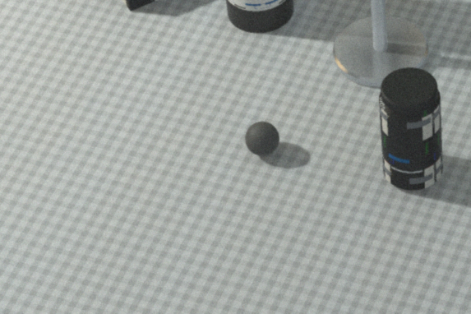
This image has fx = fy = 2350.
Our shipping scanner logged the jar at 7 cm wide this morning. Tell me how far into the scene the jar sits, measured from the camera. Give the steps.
Real size ≈ 7.0 cm (your figure)
Edge pixels: (381, 130), (441, 127)
Size in the image = √((441 − 381)² + (130 − 127)²) = 60 px
Depth = focal length × real size ÷ size in the image = 2350 × 7.0 ÷ 60 = 274.2 cm
